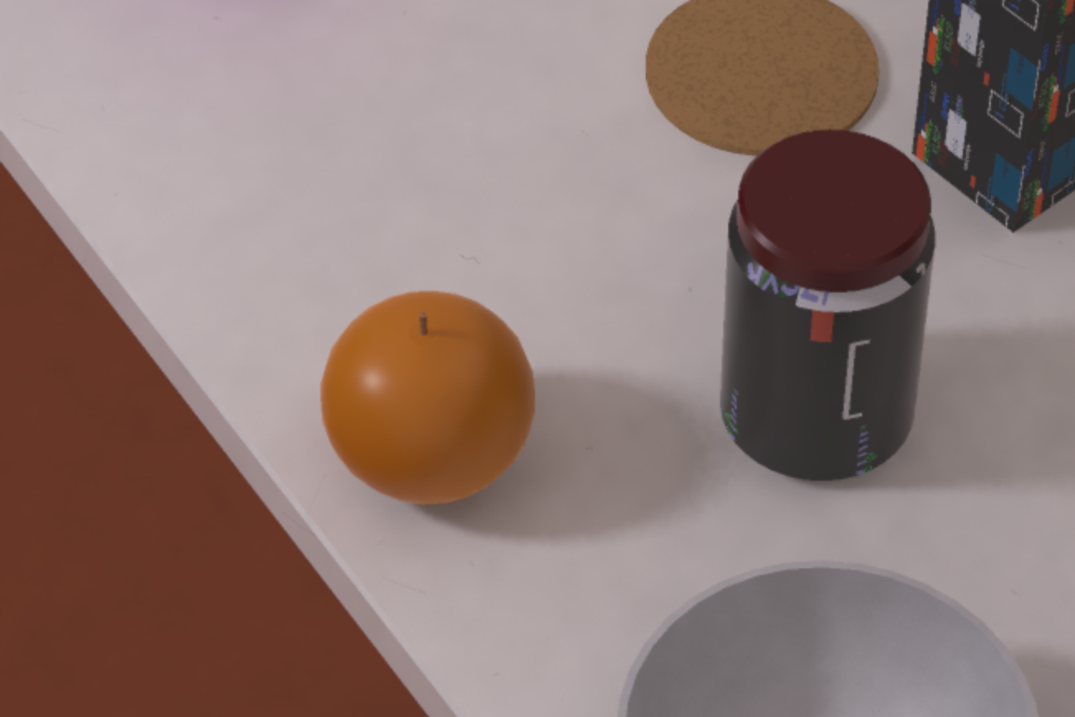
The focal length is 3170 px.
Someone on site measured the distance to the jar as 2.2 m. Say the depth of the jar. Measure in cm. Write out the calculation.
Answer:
Depth = 220.0 cm (given)
There's nothing to calculate: the depth is 220.0 cm.
